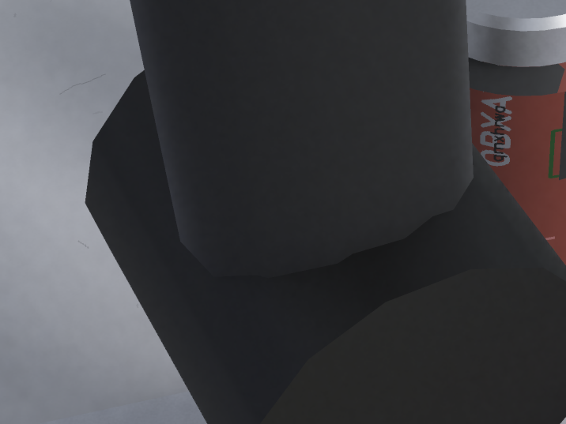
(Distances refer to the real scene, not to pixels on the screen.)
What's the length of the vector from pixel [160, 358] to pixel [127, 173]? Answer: approximately 172 millimetres
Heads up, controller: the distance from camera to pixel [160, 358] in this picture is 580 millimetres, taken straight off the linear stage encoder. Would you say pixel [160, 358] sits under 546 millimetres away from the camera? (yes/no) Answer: no
